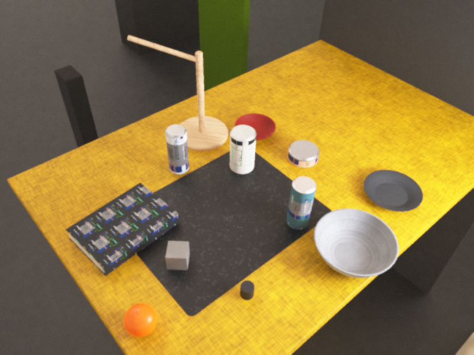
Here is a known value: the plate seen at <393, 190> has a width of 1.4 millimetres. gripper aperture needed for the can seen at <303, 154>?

83 millimetres

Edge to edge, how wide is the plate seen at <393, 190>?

Roughly 148 millimetres. The 1.4 millimetres figure must have the wrong number or unit.

